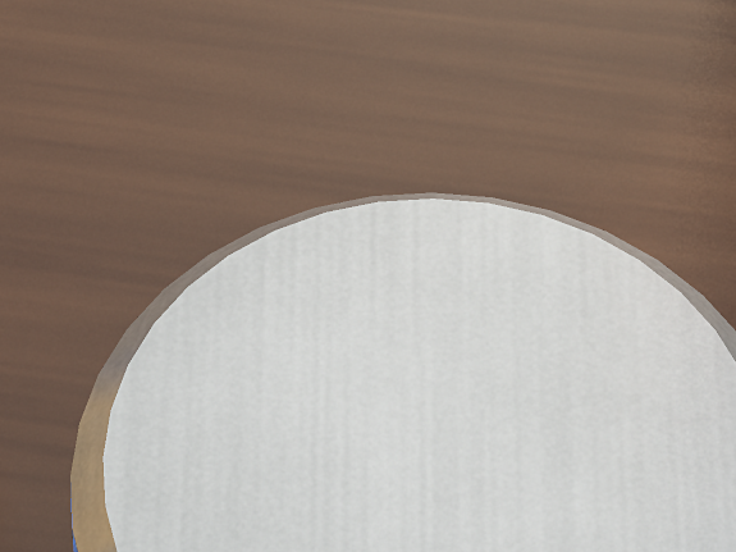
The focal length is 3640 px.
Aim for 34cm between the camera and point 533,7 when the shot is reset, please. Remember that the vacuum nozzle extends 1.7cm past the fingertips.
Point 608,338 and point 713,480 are 2cm apart.
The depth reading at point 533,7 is 51cm.
